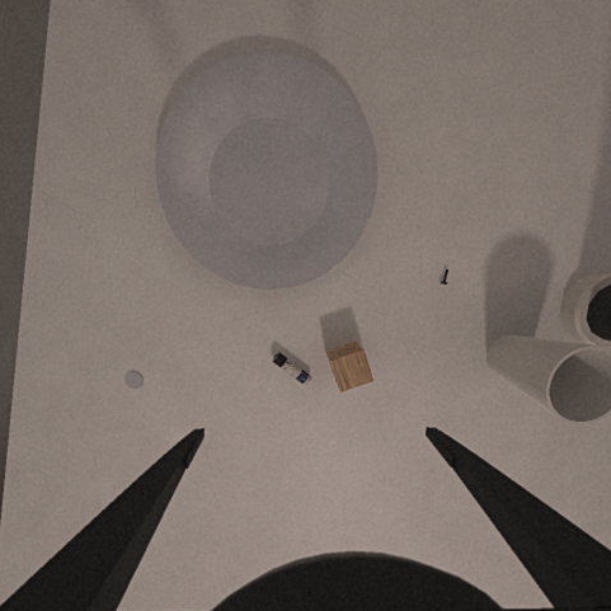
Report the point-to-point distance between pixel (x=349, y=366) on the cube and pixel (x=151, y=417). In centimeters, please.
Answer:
The Euclidean distance from pixel (x=349, y=366) on the cube to pixel (x=151, y=417) measures 25.3 cm.
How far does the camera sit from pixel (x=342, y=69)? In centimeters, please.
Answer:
Seen from the camera, pixel (x=342, y=69) lies at a depth of 29.7 cm.
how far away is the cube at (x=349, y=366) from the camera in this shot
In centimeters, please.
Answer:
The range from the camera to the cube at (x=349, y=366) is 29.4 cm.
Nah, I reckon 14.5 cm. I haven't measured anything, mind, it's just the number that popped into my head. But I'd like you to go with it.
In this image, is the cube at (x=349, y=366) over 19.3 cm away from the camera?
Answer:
Yes.
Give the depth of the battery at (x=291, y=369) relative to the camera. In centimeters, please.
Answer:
Along the camera's viewing axis, the battery at (x=291, y=369) is 31.5 cm out.
